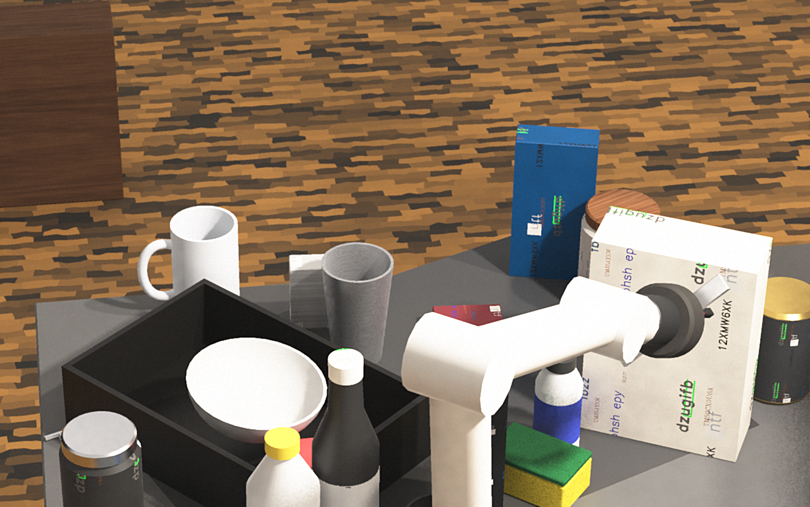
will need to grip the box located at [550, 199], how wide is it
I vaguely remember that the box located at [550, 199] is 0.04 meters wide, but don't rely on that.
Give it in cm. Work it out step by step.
Distance from the camera ~ 247.3 cm
Edges: (512, 200), (585, 205)
Size in pixels = sqrt((585 - 512)**2 + (205 - 200)**2) = 73 px
Focal length ~ 2330 px
Actual size = distance from the camera * size in pixels / focal length = 247.3 * 73 / 2330 = 7.7 cm
